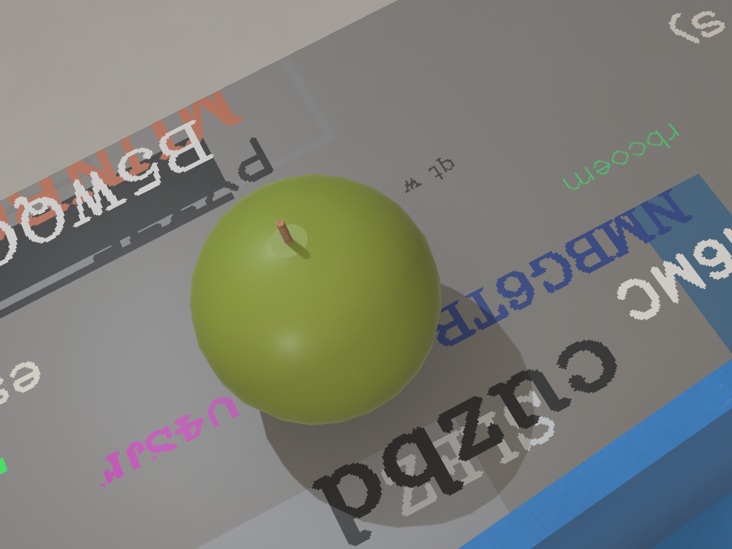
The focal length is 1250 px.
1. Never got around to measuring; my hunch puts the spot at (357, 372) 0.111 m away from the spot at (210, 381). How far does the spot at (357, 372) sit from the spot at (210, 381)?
0.084 m
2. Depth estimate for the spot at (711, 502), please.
0.373 m
